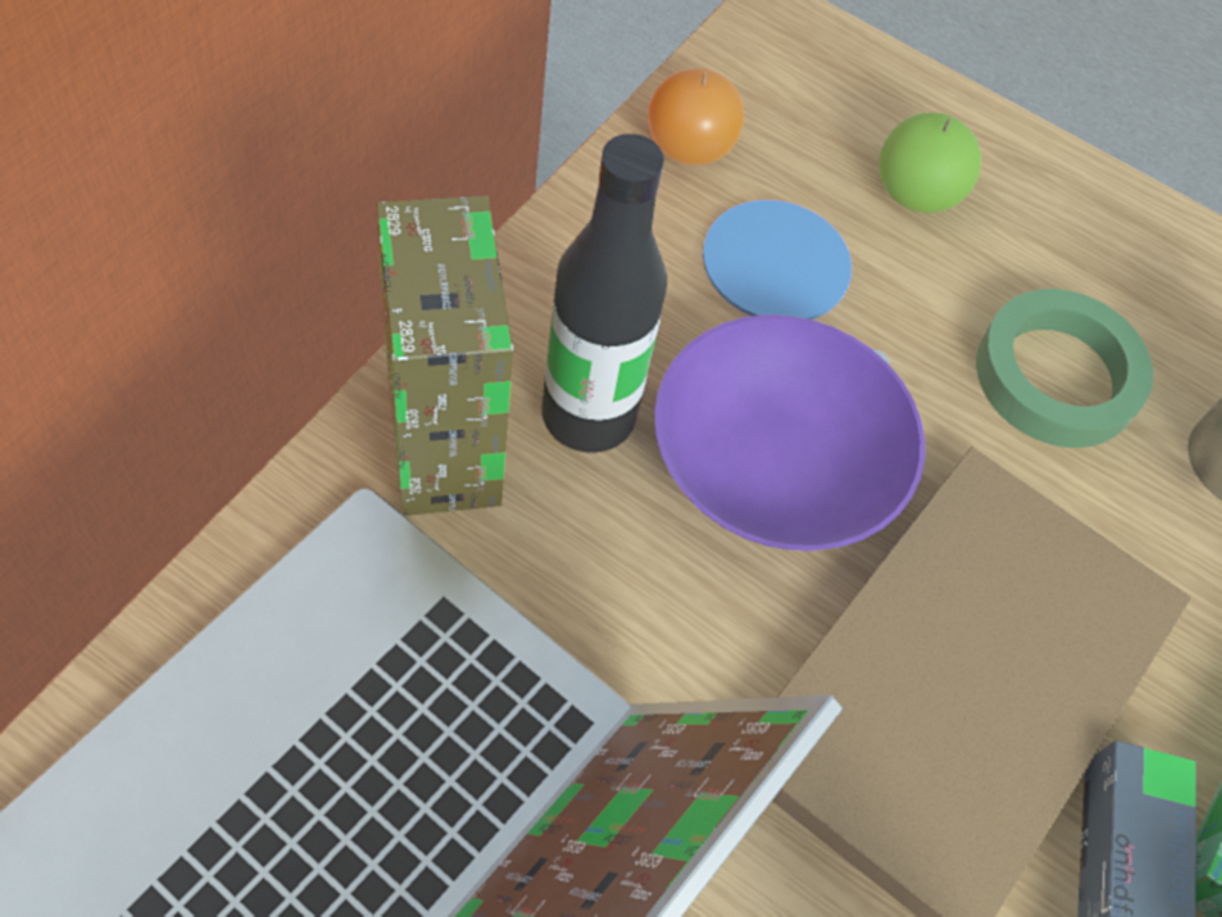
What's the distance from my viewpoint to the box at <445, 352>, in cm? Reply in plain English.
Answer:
Around 65.4 centimeters.
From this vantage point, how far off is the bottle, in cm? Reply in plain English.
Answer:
It's roughly 70 centimeters from the lens.
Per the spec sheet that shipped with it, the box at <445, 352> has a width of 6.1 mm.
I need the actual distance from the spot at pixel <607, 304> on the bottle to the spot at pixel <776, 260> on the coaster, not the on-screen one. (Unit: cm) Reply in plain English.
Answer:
About 24.6 centimeters, straight-line.
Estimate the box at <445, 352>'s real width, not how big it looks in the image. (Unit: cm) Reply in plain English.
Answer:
About 6.1 centimeters, going by the photo. Is 6.1 mm a typo?
